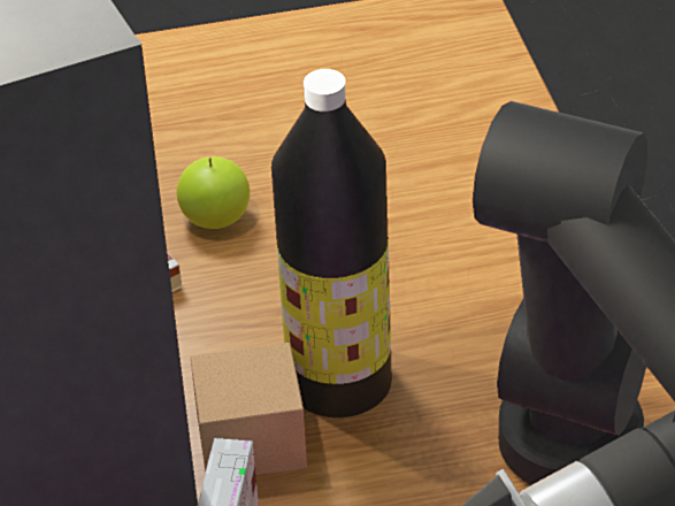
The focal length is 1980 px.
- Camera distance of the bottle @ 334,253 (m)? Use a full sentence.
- The depth of the bottle @ 334,253 is 1.51 metres.
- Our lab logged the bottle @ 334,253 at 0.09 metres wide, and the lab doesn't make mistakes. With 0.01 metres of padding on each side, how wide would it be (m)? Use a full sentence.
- That would be 0.11 metres.
